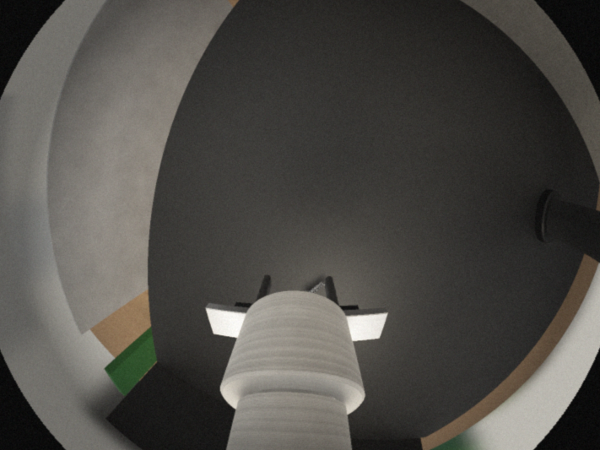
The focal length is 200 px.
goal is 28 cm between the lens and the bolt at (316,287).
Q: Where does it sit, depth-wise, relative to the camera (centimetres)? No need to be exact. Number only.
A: 23
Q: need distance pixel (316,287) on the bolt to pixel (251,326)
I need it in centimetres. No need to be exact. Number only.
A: 16
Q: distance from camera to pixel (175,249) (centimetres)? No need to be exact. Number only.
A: 26
